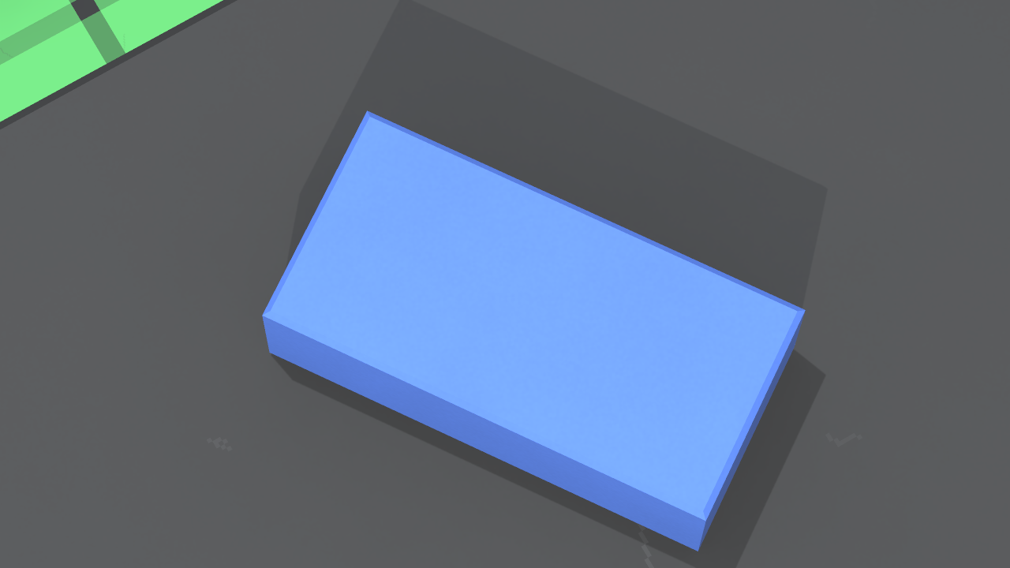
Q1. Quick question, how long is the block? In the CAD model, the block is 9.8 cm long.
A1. 9.8 cm

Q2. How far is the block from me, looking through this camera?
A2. 76.3 cm

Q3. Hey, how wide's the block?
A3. 5.4 cm

